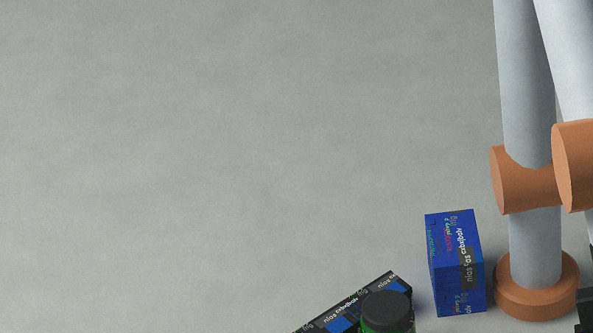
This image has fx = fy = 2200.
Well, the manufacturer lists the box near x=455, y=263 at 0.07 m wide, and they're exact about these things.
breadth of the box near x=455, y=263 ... 0.07 m
